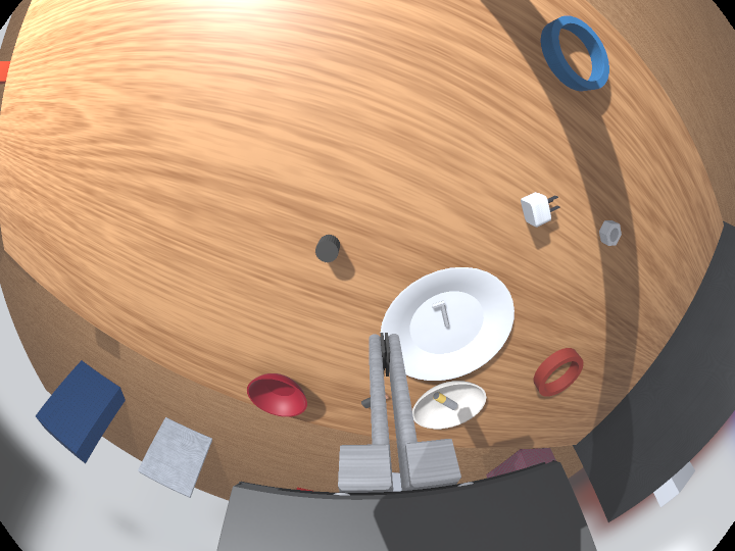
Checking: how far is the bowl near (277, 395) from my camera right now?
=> about 402mm
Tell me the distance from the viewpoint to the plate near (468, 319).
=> about 340mm
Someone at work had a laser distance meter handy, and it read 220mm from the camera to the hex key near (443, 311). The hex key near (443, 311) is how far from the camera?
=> 220mm
